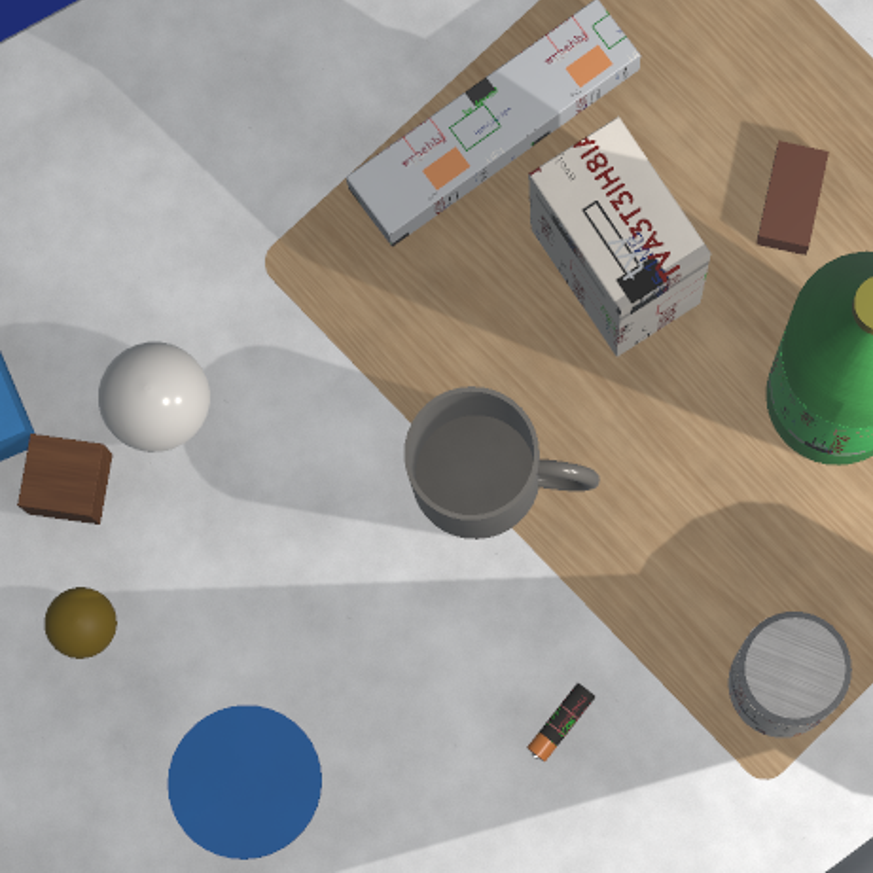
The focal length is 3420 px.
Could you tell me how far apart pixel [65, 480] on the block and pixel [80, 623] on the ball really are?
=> My estimate is 0.09 m.
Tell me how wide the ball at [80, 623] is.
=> Probably around 0.04 m.
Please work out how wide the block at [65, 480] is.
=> Just about 0.05 m.
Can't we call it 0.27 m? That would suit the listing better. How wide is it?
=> Approximately 0.05 m.
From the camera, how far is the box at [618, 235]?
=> Roughly 1.97 m.
